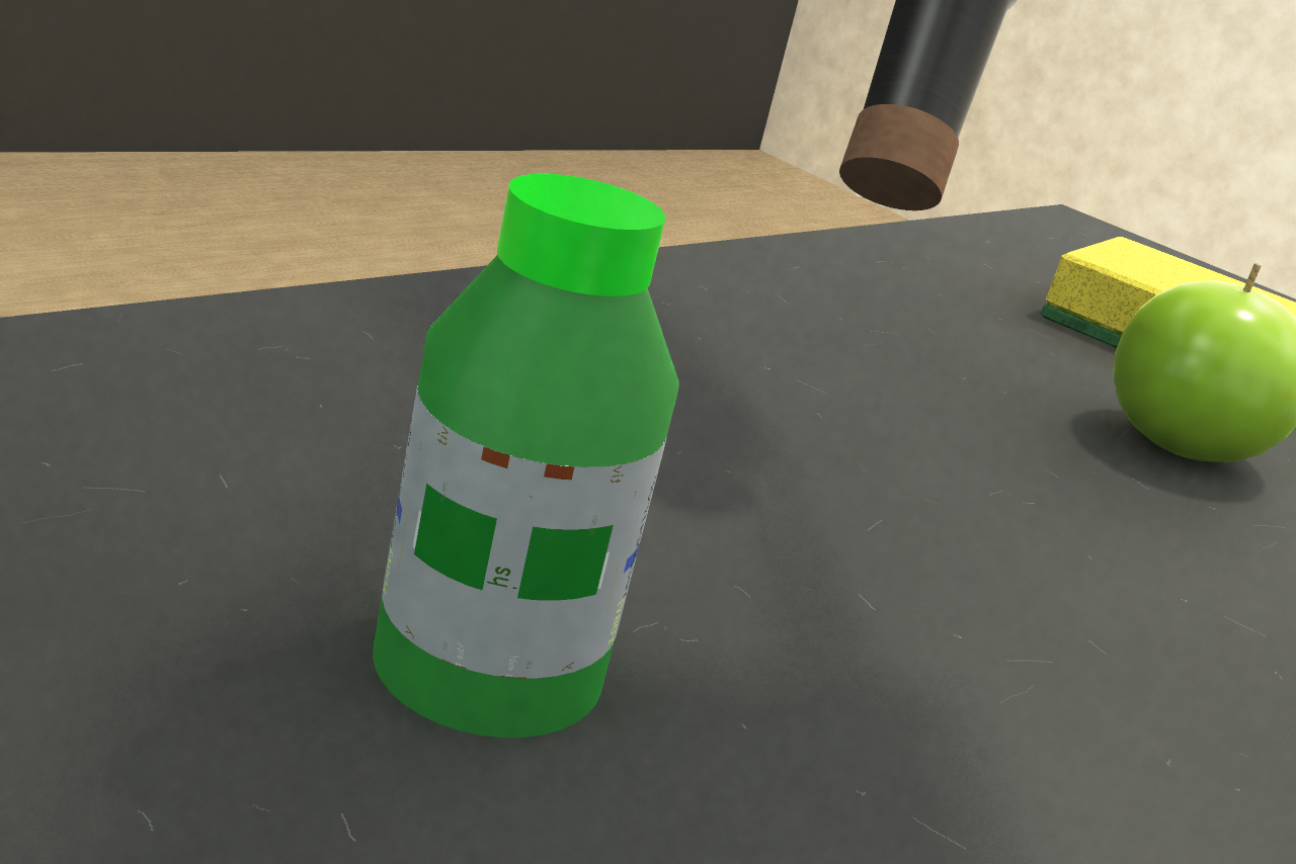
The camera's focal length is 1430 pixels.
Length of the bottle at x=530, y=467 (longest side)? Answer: 113 mm
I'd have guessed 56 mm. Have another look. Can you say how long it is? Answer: 113 mm
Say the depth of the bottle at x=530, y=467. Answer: 264 mm
